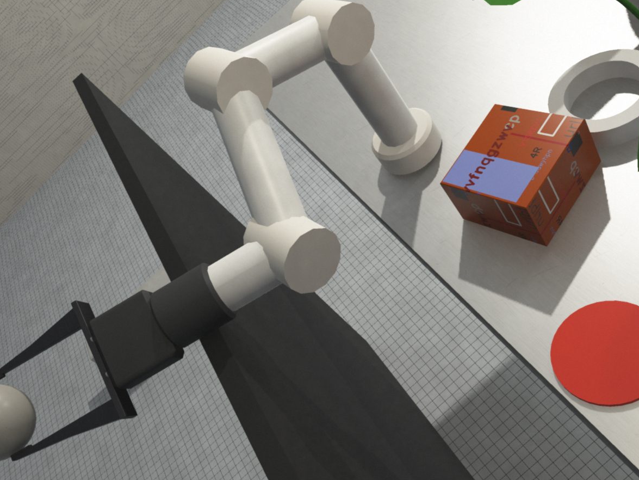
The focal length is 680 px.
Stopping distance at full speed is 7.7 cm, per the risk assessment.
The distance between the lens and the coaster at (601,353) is 55 cm.
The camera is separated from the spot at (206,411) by 190.1 cm.
